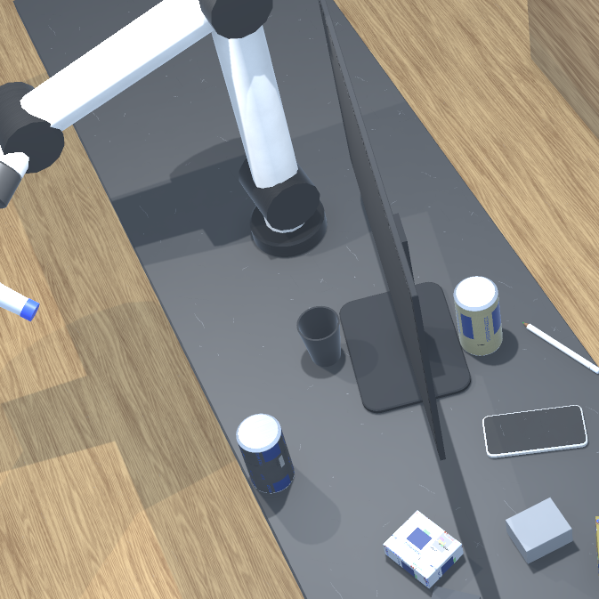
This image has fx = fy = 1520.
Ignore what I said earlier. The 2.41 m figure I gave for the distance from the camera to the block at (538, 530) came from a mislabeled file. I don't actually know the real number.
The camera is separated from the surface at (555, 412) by 2.25 m.
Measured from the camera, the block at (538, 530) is 2.11 m away.
